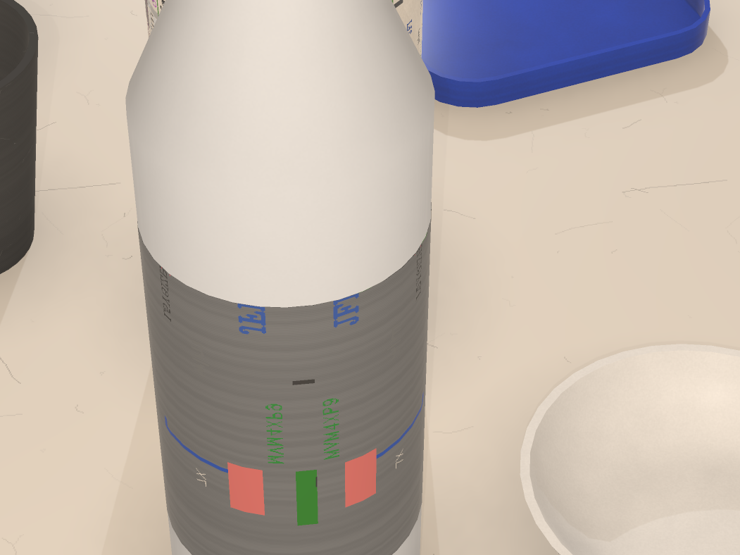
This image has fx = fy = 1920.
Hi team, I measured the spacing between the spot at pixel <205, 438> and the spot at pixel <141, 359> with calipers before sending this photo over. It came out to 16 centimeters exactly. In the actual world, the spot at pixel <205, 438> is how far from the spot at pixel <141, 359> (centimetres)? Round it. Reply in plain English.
Taking depth into account, the spot at pixel <205, 438> and the spot at pixel <141, 359> are 16 centimeters apart.
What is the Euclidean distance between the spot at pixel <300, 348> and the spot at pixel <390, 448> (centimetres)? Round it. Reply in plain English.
Straight-line distance, the spot at pixel <300, 348> to the spot at pixel <390, 448>: 5 centimeters.
